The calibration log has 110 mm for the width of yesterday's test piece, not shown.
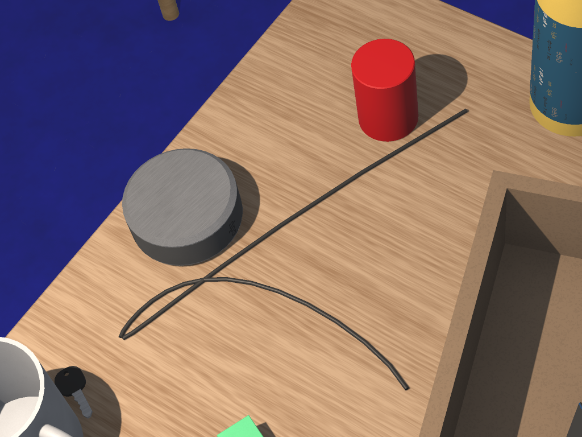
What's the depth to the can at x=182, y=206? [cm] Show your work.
True size ≈ 8.3 cm
Opposite edges: (129, 227), (237, 186)
Size in the image = √((237 - 129)² + (227 - 186)²) = 116 px
Focal length ≈ 1250 px
Depth = focal length × true size / size in the image = 1250 × 8.3 / 116 = 89.4 cm
